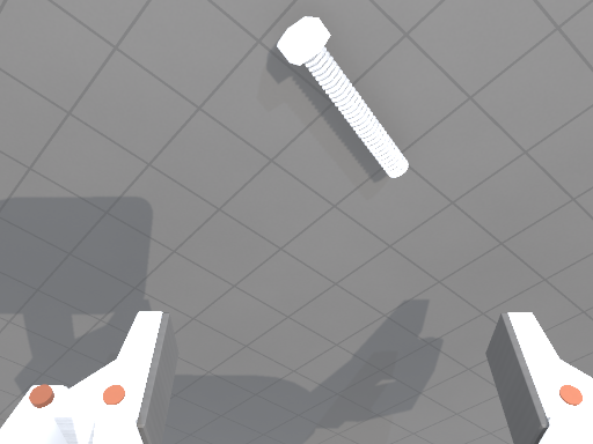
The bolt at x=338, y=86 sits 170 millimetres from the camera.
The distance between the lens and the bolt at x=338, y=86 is 170 millimetres.
